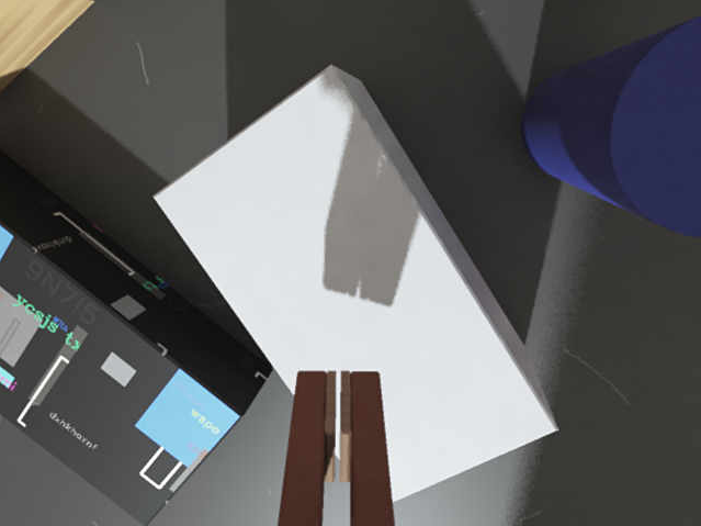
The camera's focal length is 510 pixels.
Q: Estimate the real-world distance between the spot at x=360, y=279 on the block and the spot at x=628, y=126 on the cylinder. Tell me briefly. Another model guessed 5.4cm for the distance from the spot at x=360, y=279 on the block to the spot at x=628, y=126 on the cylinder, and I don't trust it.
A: Just about 6.3cm.
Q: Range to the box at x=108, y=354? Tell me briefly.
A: About 15.5cm from the camera.
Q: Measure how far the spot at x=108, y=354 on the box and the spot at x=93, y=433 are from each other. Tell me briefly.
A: 2.9cm or so.
